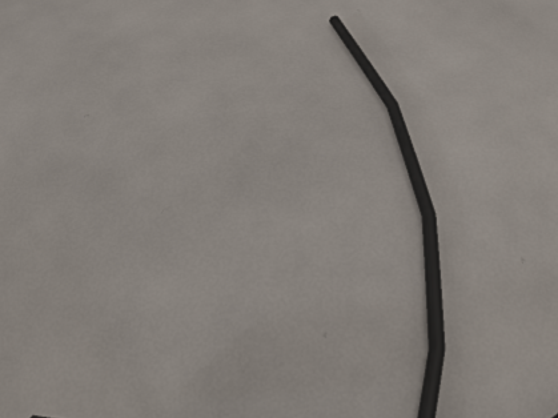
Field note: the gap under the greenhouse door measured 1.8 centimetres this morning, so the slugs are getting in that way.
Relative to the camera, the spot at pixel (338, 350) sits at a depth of 12.1 centimetres.
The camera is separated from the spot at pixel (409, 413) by 11.2 centimetres.
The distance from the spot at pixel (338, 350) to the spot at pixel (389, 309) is 1.6 centimetres.
